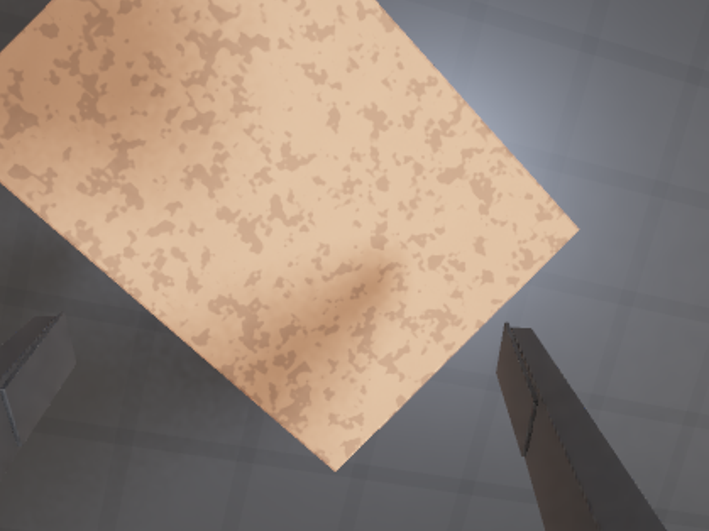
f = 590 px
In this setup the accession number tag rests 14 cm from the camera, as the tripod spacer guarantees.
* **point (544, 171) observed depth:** 16.2 cm
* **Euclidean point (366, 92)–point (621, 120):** 7.8 cm
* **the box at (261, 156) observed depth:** 13.2 cm
